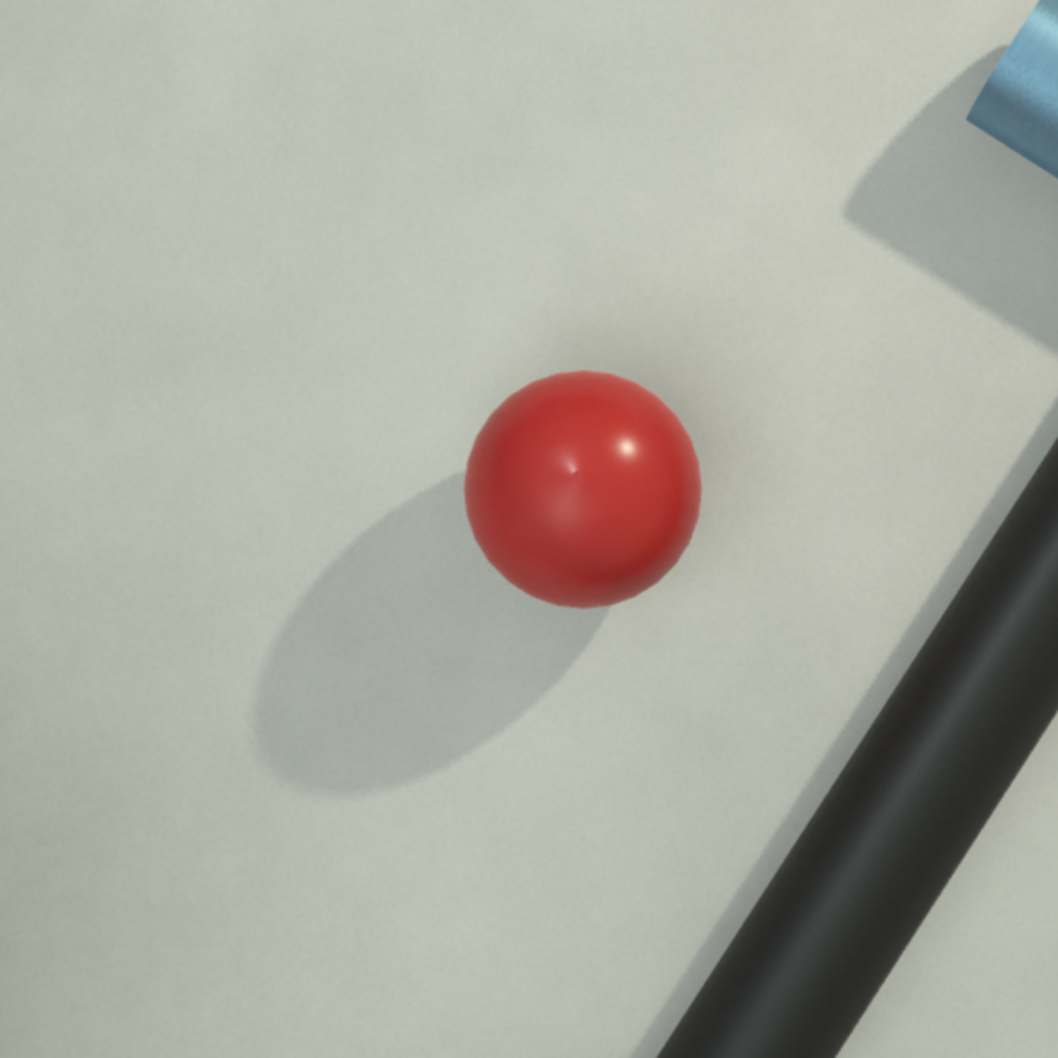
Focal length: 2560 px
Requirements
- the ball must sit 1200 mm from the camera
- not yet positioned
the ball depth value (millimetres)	406
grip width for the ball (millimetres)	38
